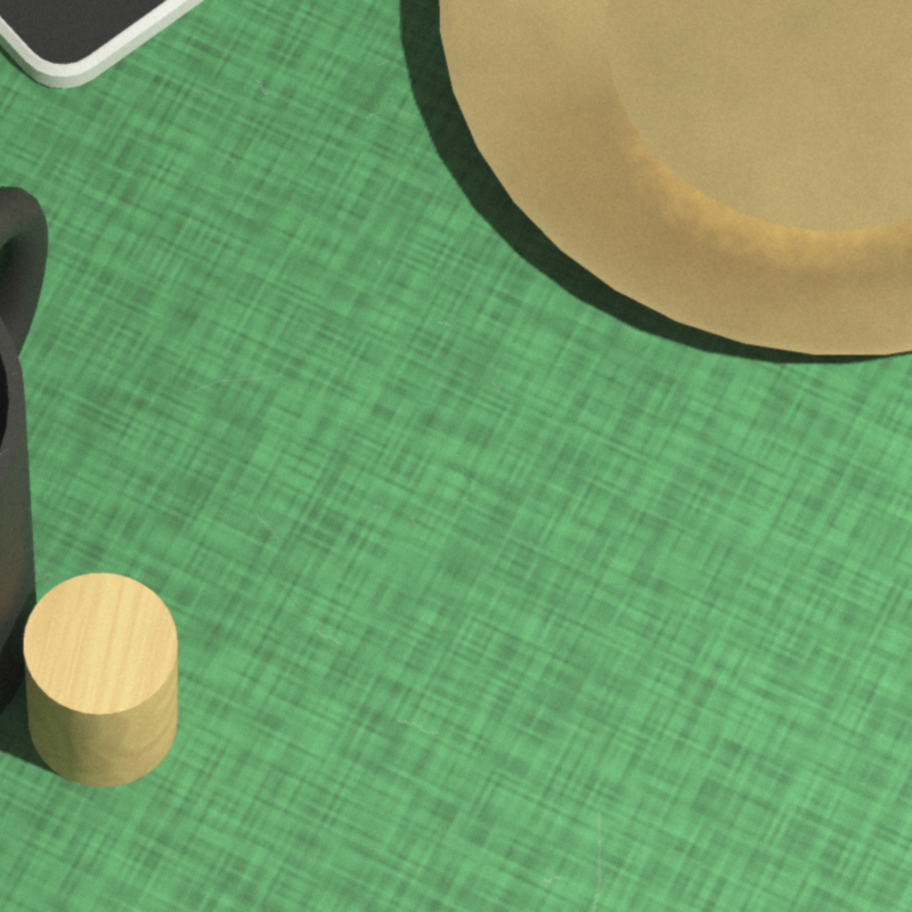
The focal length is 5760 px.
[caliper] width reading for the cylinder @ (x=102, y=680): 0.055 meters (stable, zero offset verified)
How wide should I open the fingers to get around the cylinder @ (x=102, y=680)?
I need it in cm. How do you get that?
True size ≈ 5.5 cm, as given
So the width is 5.5 cm.
